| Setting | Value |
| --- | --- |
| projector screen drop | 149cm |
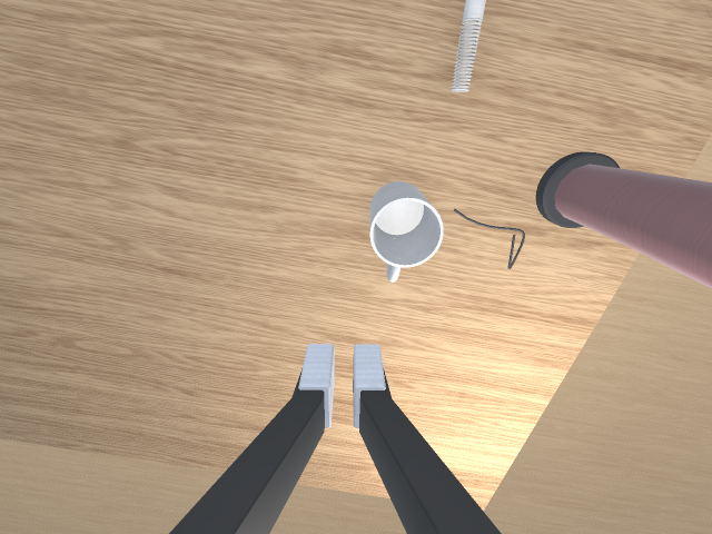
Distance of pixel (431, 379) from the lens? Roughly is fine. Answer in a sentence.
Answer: Pixel (431, 379) sits about 52cm away.
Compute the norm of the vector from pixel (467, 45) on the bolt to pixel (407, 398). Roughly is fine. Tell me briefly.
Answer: About 51cm, straight-line.
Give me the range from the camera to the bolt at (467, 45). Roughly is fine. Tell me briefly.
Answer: Roughly 31cm.
